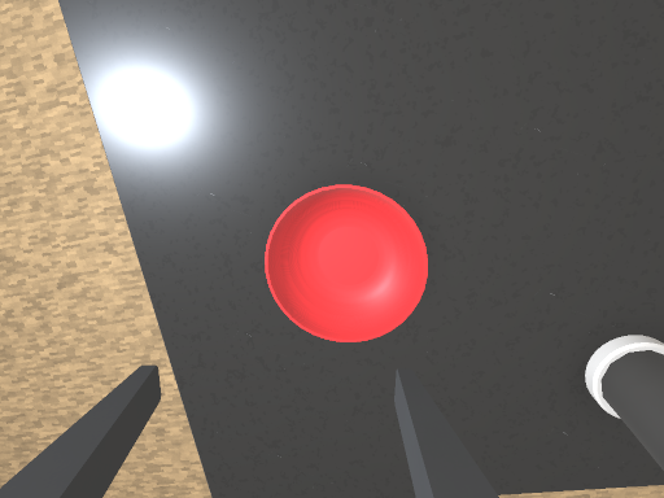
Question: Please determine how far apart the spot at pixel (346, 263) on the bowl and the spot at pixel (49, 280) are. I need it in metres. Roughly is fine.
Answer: About 1.12 m.

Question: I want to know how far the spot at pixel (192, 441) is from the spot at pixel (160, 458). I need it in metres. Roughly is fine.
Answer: About 0.13 m.

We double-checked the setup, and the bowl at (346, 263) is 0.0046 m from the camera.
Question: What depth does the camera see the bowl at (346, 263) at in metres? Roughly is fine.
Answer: I think there's been a mix-up: it looks like 0.45 m, not 0.0046 m.

